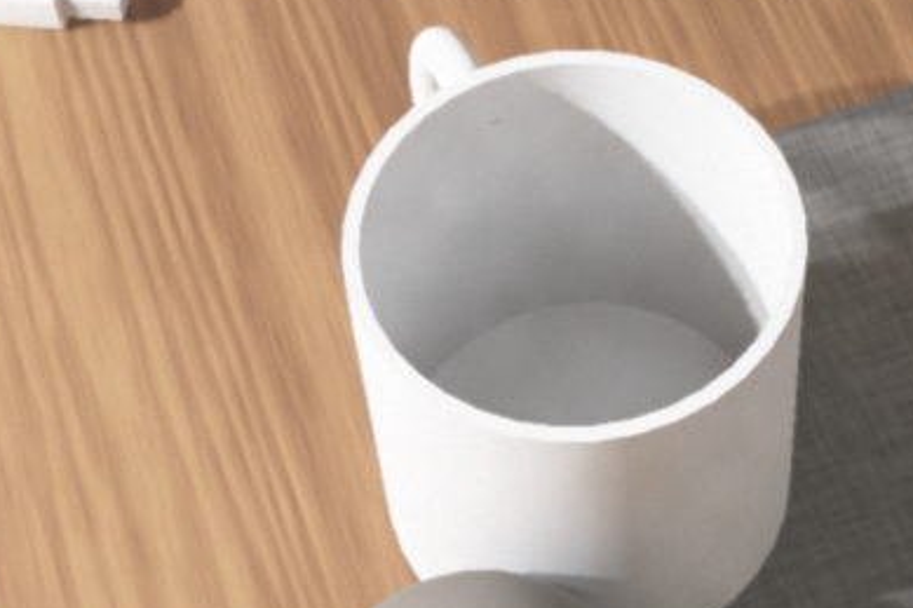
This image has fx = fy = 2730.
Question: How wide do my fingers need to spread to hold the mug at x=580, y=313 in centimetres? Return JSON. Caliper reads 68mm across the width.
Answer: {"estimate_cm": 6.8}

